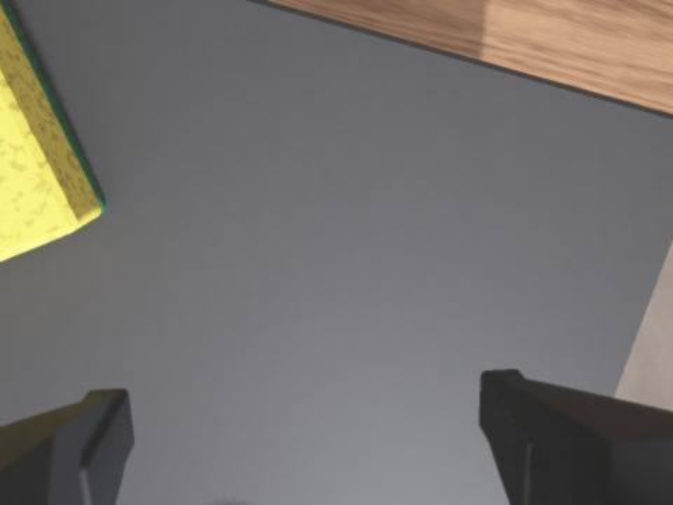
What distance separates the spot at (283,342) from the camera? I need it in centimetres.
It's roughly 20 cm from the lens.
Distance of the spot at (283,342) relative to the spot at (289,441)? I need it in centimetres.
approx 3.6 cm
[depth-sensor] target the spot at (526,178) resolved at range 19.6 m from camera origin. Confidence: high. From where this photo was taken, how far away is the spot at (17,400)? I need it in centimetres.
19.5 cm.
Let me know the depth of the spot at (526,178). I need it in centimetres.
It looks closer to 19.6 cm, so I'd double-check that 19.6 m.
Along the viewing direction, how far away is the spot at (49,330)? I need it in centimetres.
19 cm from the camera.
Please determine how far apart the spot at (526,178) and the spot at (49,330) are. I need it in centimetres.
About 16.1 cm.
